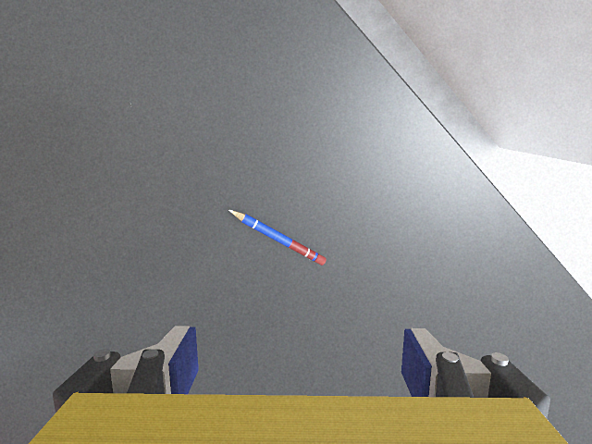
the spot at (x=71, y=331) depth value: 15.3in
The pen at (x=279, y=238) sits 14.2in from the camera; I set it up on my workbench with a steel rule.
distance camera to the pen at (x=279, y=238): 14.2in
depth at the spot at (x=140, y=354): 4.6in
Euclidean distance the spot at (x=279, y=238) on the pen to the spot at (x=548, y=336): 13.7in
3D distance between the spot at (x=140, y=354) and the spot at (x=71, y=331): 13.5in
